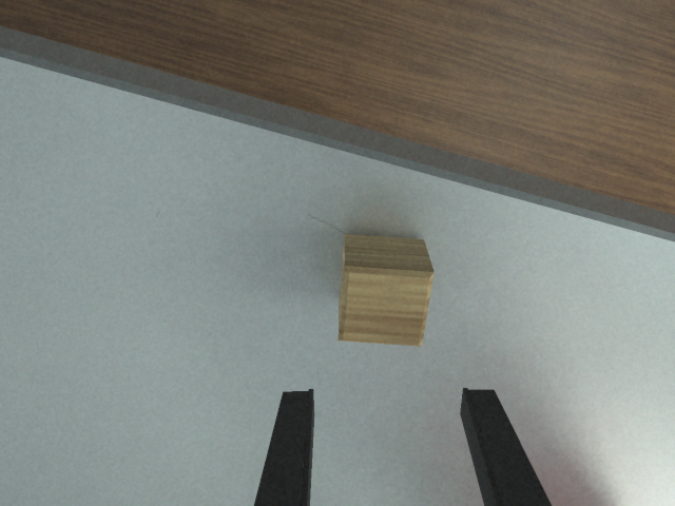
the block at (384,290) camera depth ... 6.1 inches.
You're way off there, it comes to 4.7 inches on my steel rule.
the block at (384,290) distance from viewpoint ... 4.7 inches.
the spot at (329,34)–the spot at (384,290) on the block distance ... 29.1 inches.
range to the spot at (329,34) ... 31.1 inches.
